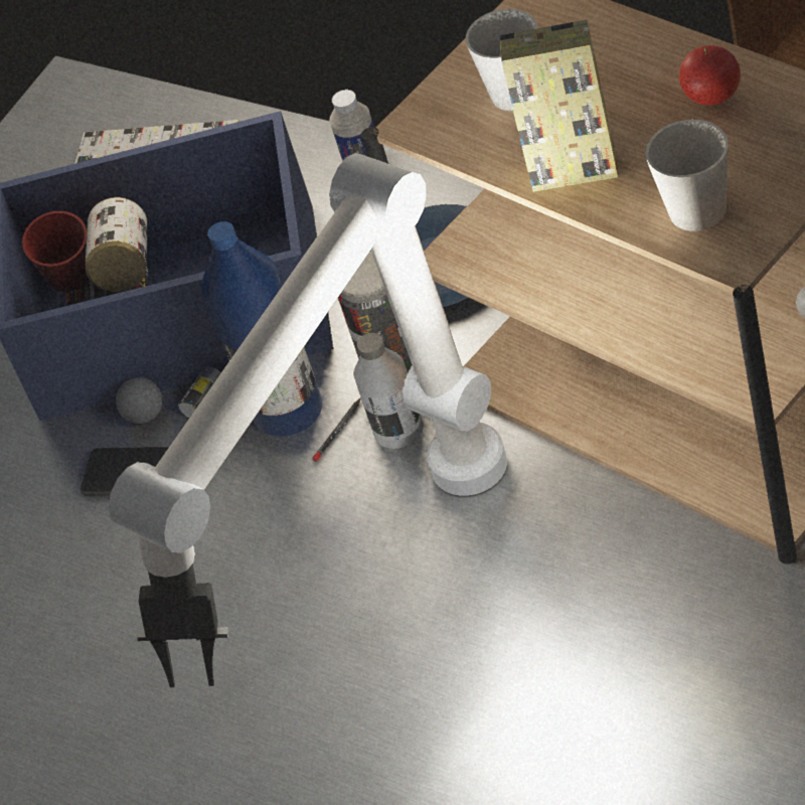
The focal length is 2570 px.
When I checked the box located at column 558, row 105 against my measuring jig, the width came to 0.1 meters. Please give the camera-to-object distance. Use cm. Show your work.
Physical size: about 10.0 cm (given)
Edges: (514, 115), (603, 96)
Size in the image = sqrt((603 - 514)^2 + (115 - 96)^2) = 91 px
Depth = focal length * physical size / size in the image = 2570 * 10.0 / 91 = 282.4 cm
